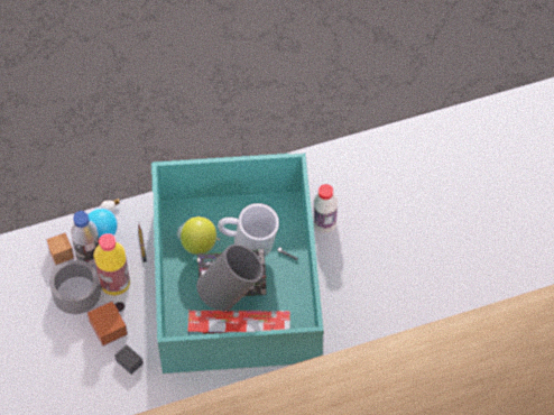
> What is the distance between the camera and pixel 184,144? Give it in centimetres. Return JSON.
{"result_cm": 414}
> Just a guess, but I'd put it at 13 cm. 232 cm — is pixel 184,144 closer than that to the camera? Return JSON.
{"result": false}
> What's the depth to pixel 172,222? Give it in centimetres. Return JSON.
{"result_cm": 305}
